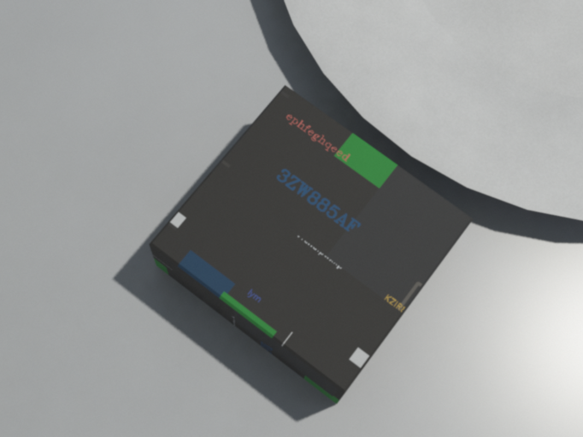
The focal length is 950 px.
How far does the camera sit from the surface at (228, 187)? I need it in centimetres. Estimated at 30.5 cm.
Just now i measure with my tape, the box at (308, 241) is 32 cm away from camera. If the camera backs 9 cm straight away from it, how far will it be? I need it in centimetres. Going by the figure you gave, it's 41 cm.
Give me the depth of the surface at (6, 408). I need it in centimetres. The depth is 32.7 cm.
